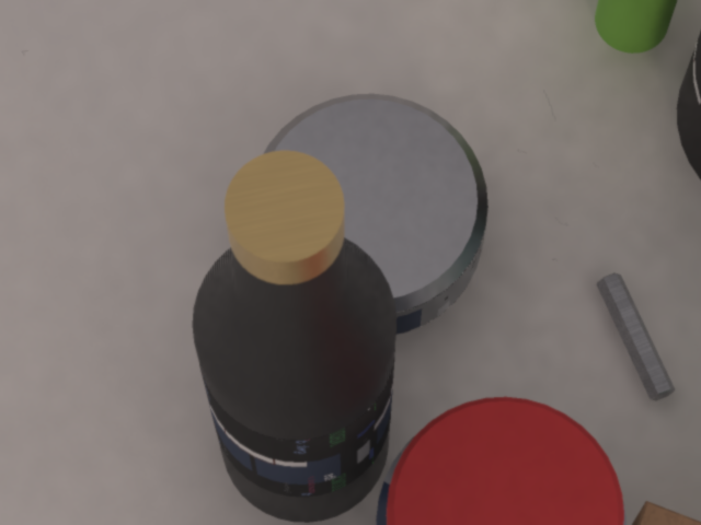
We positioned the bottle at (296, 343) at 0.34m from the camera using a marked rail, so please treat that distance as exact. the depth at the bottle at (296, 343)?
0.34m
